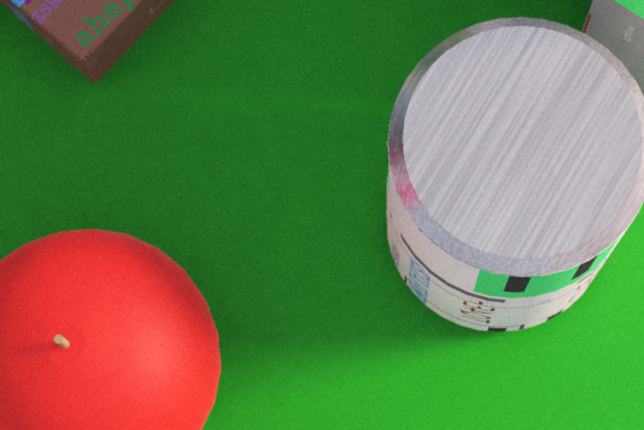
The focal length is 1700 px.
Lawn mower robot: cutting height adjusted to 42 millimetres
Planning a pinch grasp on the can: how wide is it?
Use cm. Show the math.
Distance ≈ 46.7 cm
Edge pixels: (398, 96), (615, 244)
Size in the image = √((615 - 398)² + (244 - 96)²) = 263 px
True size = distance × size in the image / focal length = 46.7 × 263 / 1700 = 7.2 cm
